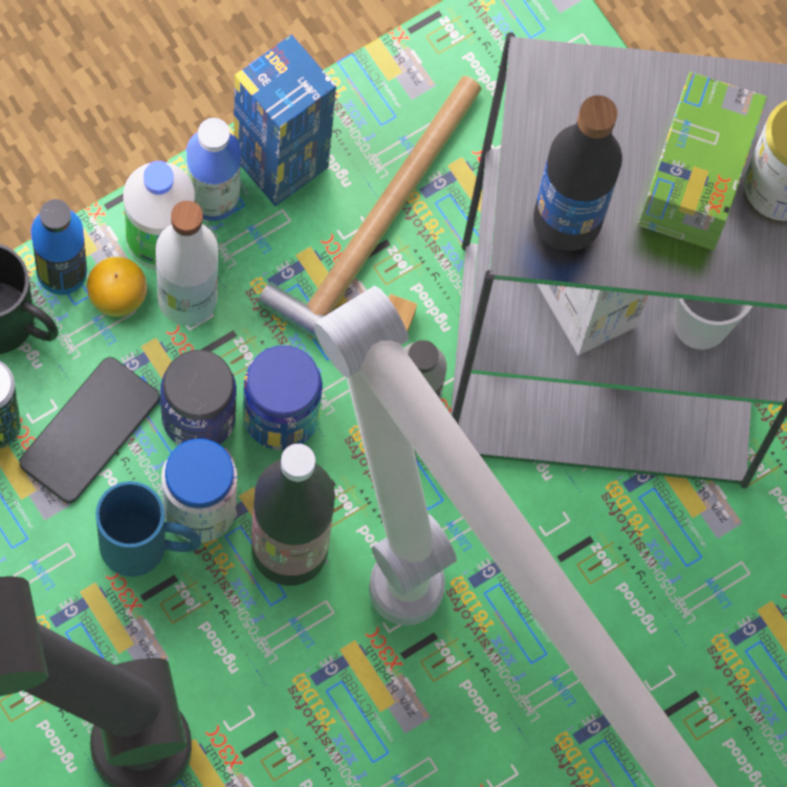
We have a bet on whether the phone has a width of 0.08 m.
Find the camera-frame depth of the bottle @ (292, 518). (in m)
3.1
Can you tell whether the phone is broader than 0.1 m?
No
